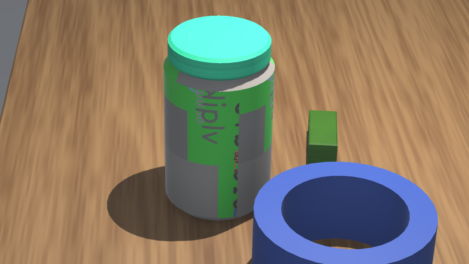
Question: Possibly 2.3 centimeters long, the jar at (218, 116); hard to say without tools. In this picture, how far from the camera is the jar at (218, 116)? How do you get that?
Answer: Physical span ≈ 13.2 cm
Edges: (219, 15), (219, 220)
Span in the image = 220 − 15 = 205 px
Focal length ≈ 1130 px
Distance from the camera = focal length × physical span ÷ span in the image = 1130 × 13.2 ÷ 205 = 72.8 cm
